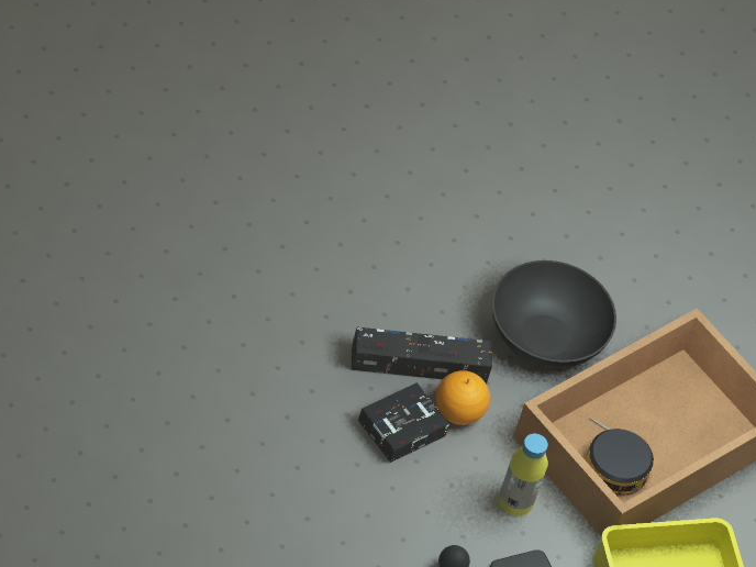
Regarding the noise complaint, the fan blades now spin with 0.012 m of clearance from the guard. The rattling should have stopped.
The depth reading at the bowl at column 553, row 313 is 5.3 m.
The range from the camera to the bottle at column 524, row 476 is 5 m.
